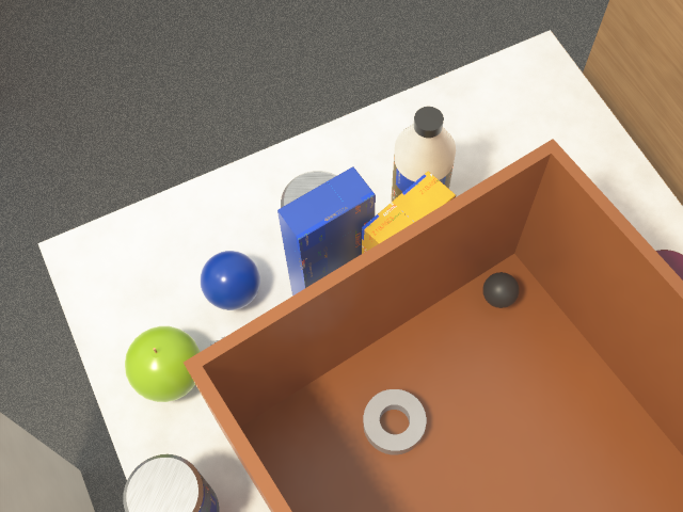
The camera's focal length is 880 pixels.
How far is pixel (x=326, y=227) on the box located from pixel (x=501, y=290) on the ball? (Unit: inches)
about 9.5 in
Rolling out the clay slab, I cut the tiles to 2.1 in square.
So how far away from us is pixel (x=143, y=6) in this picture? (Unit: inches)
about 91.8 in
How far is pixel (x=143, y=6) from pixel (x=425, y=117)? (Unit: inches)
about 65 in
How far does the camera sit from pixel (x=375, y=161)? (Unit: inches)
about 42.5 in
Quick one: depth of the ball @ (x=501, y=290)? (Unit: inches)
about 37.8 in
